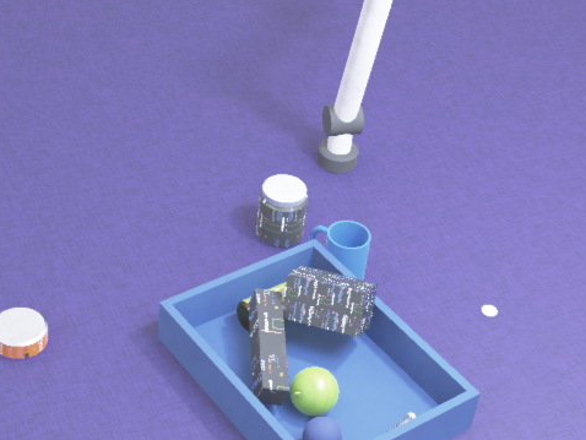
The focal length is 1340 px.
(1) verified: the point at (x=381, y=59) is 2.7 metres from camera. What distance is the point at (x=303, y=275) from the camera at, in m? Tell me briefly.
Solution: 1.99 metres from the camera.
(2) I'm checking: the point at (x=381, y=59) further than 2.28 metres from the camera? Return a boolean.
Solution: True
